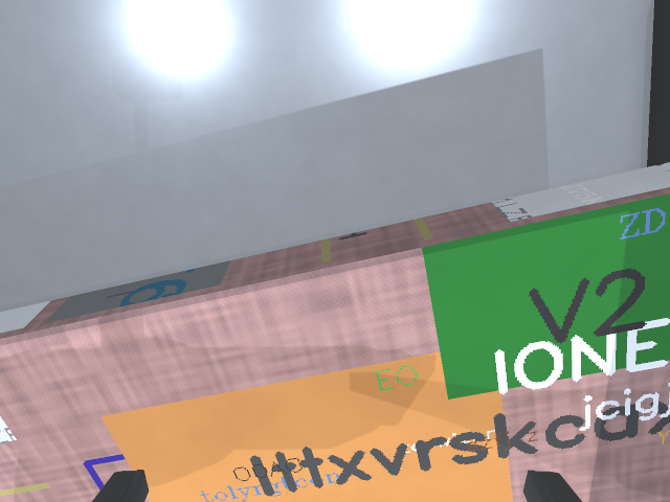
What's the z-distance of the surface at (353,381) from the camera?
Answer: 18.9 cm
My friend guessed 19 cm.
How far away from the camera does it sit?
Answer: 18.9 cm
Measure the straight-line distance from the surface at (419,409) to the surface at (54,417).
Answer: 15.3 cm
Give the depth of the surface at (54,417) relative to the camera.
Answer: 19.4 cm
